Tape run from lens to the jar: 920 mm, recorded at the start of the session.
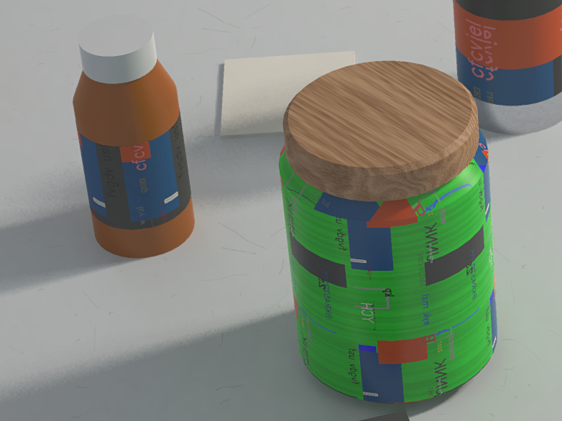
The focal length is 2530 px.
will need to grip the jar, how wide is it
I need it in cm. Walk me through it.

Depth ≈ 92.0 cm (from the question)
Endpoints: (287, 237), (492, 227)
Span in the image = √((492 − 287)² + (237 − 227)²) = 205 px
True span = depth × span in the image ÷ focal length = 92.0 × 205 ÷ 2530 = 7.5 cm
